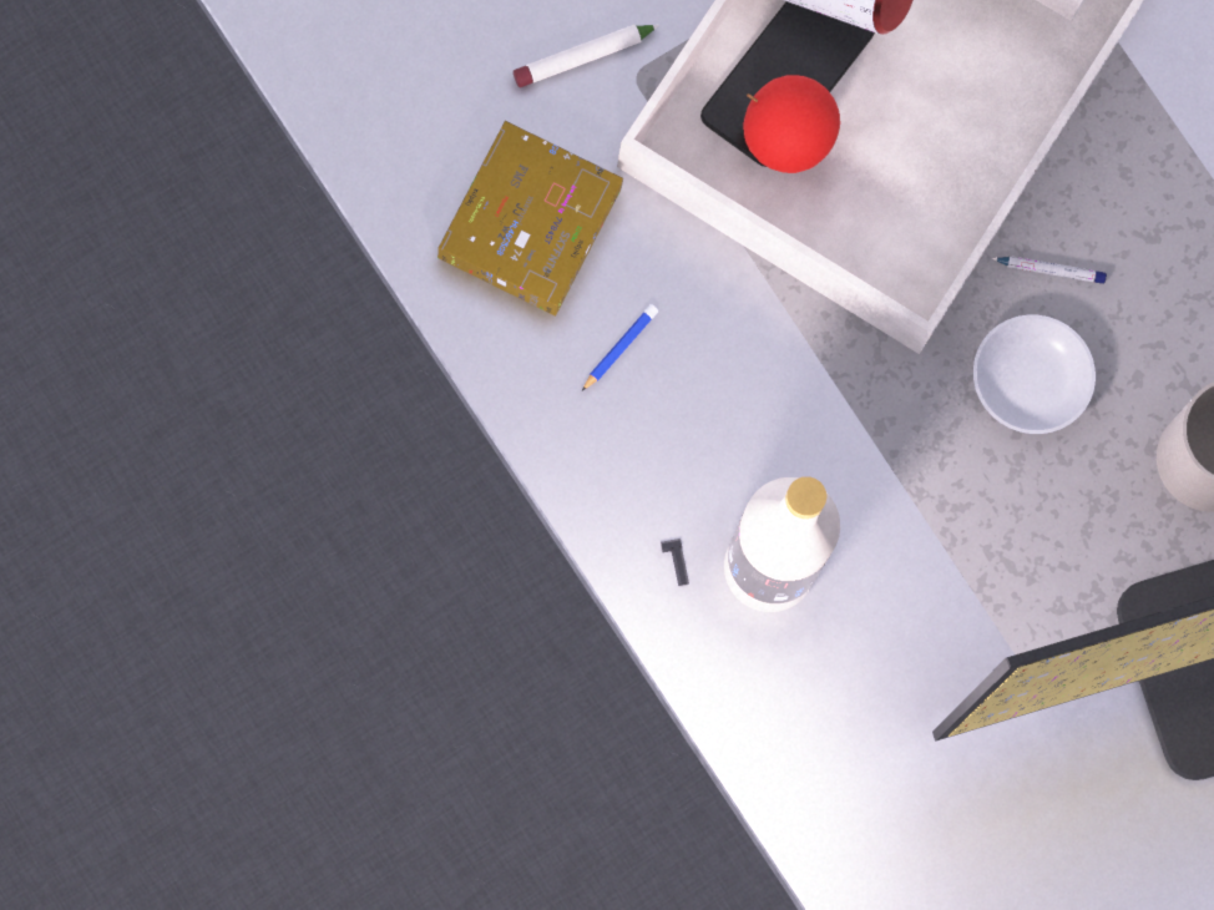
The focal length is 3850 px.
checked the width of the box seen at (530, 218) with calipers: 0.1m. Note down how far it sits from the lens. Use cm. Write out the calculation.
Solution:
Physical size = 10.0 cm (as stated)
Opposite edges: (471, 188), (590, 248)
Size in pixels = √((590 − 471)² + (248 − 188)²) = 133 px
Depth = focal length × physical size ÷ size in pixels = 3850 × 10.0 ÷ 133 = 289.5 cm
